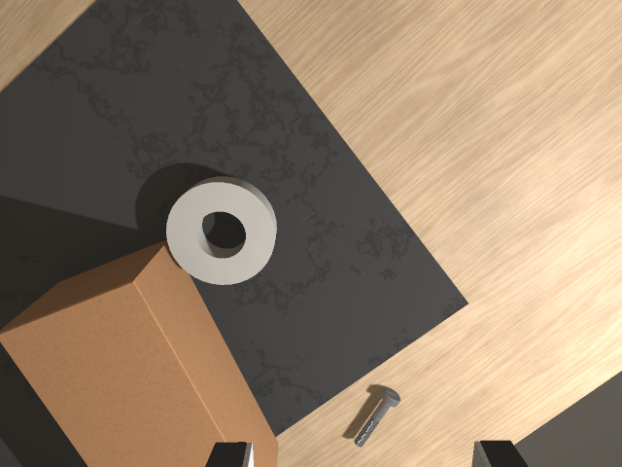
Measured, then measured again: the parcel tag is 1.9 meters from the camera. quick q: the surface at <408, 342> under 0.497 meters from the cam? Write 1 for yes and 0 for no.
1
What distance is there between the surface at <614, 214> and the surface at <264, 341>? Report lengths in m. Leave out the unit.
0.268
